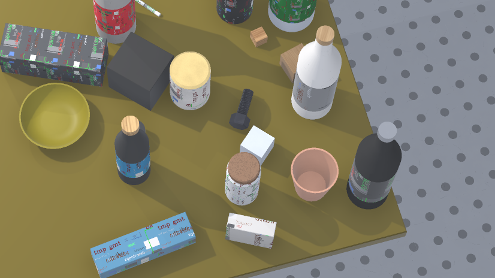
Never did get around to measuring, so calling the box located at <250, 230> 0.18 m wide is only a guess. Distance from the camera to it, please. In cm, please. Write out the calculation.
True size ≈ 8.3 cm
Opposite edges: (226, 225), (273, 235)
Size in the image = √((273 - 226)² + (235 - 225)²) = 48 px
Focal length ≈ 1530 px
Depth = focal length · true size / size in the image = 1530 · 8.3 / 48 = 264.6 cm
